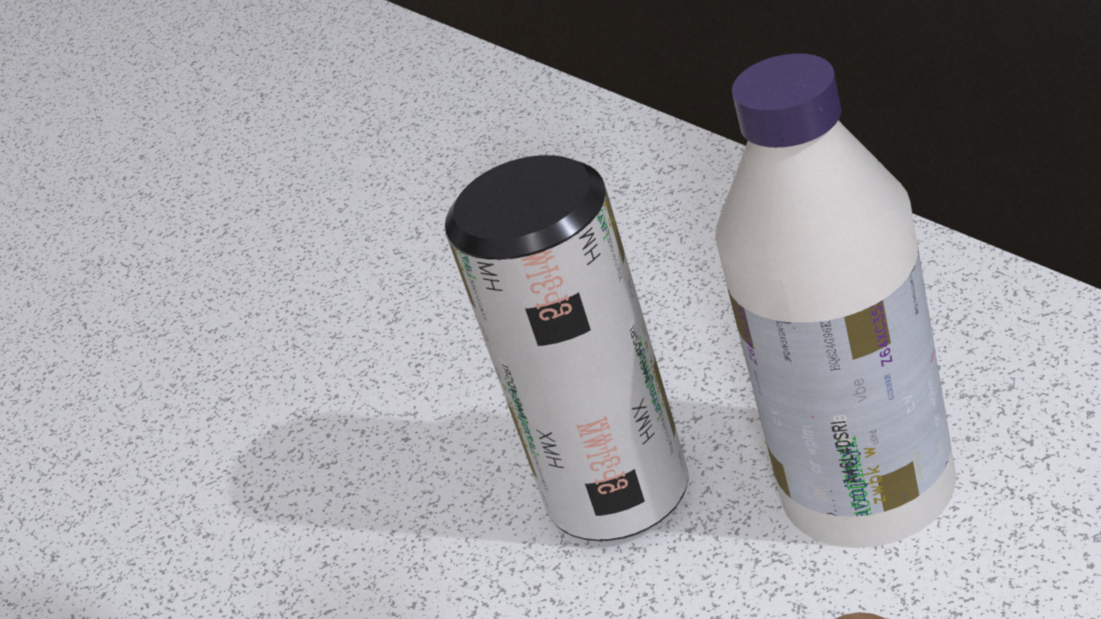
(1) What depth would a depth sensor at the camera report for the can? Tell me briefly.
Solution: About 56.6 centimeters from the camera.
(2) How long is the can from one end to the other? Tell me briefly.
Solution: Estimated 13.9 centimeters.
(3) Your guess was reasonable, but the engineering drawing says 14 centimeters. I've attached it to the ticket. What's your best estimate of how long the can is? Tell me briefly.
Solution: 14 centimeters, as you mentioned.
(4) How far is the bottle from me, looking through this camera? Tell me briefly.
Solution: 53.6 centimeters.
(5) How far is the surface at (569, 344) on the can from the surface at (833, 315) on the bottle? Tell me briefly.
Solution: 8.7 centimeters
